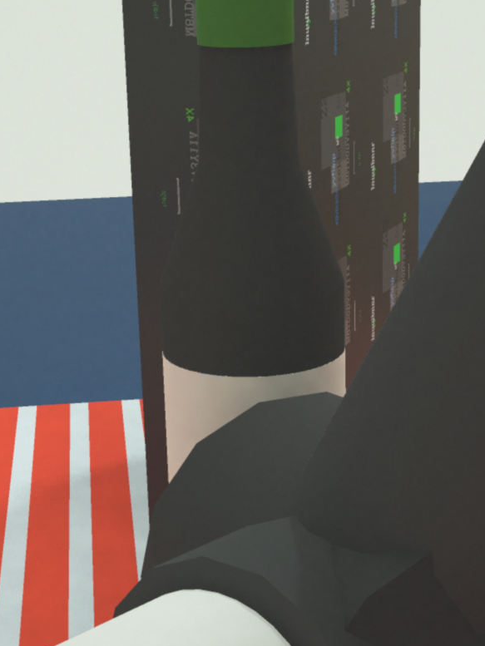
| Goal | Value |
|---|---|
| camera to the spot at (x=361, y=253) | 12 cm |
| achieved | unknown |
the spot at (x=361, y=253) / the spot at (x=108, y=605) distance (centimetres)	20
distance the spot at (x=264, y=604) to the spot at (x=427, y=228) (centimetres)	421
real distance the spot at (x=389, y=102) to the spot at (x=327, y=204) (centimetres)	8
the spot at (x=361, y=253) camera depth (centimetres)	64
